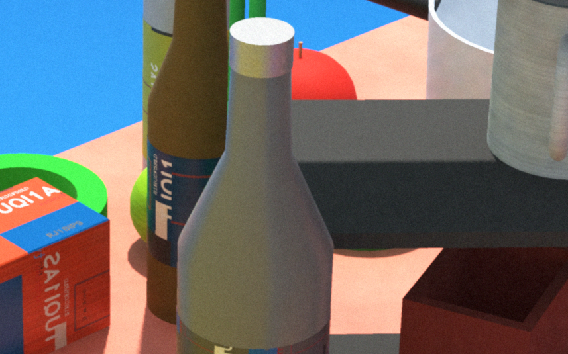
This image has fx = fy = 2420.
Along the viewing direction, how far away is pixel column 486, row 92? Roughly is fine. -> That's 160 centimetres.
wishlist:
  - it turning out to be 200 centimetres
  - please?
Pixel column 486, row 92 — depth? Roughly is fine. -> About 160 centimetres.
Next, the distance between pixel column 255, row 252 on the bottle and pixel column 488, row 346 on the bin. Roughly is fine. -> They're about 21 centimetres apart.
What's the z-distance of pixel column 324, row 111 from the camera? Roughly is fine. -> Roughly 135 centimetres.
